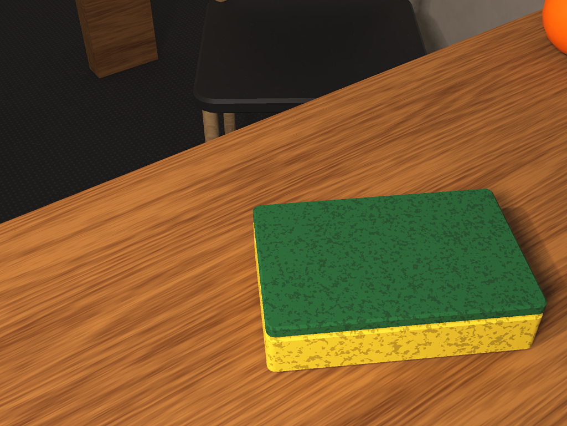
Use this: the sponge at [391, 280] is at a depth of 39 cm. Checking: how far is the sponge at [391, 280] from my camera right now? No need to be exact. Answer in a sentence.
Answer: I'll go with the given 39 cm.
